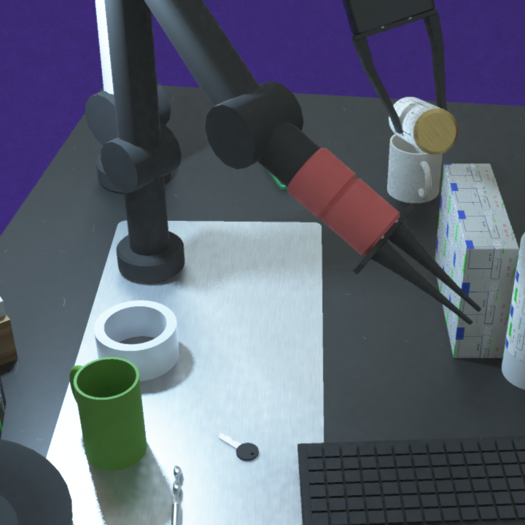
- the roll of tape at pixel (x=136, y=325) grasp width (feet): 0.3
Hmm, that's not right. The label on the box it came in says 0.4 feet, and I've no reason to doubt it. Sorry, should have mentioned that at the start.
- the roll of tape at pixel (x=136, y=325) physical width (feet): 0.4
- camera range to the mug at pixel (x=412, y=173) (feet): 6.3
